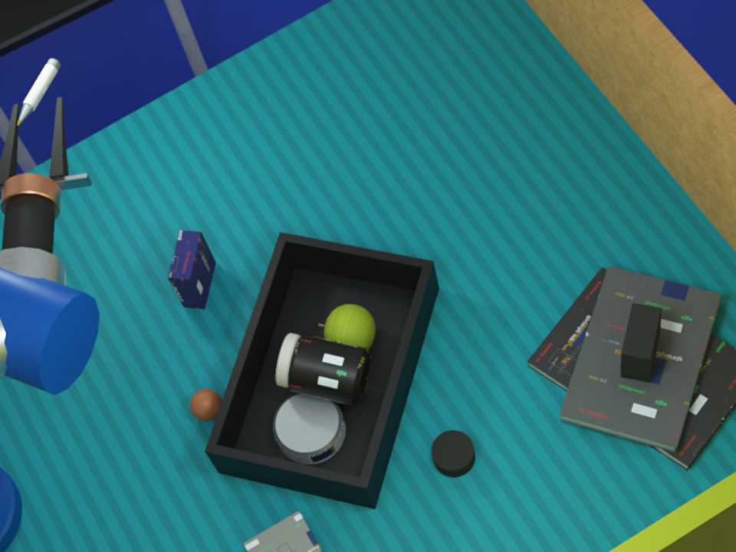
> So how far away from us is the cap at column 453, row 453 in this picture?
Close to 1.86 m.
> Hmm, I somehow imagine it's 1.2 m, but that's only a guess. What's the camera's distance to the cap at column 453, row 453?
1.86 m, roughly.
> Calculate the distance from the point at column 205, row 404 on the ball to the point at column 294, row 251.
About 0.23 m.
